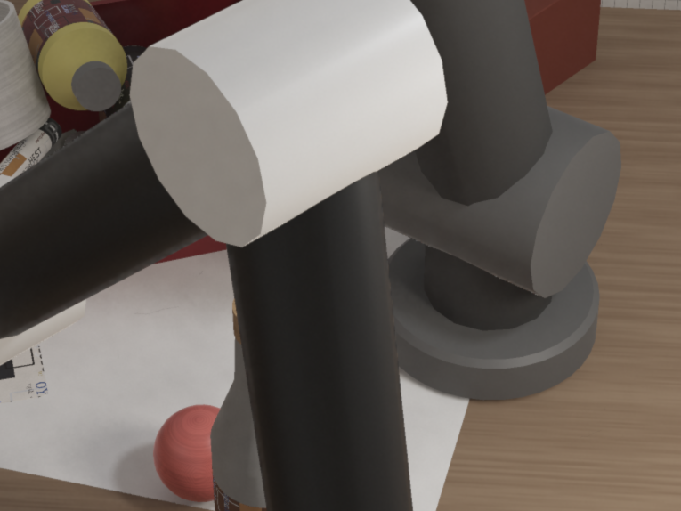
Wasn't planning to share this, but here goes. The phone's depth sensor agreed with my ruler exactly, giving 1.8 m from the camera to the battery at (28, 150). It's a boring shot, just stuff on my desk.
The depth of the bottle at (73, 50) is 1.79 m.
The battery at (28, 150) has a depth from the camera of 1.8 m.
